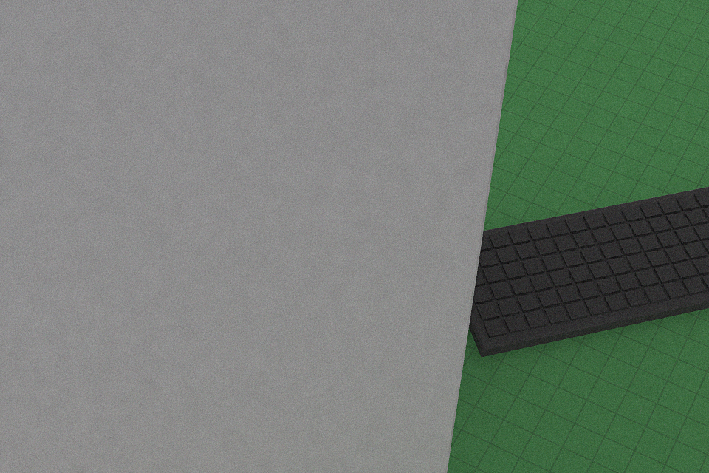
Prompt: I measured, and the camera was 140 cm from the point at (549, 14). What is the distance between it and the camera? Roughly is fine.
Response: 140 cm

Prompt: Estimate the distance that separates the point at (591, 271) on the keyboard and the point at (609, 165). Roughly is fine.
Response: About 16 cm

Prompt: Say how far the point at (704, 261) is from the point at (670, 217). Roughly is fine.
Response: About 6 cm

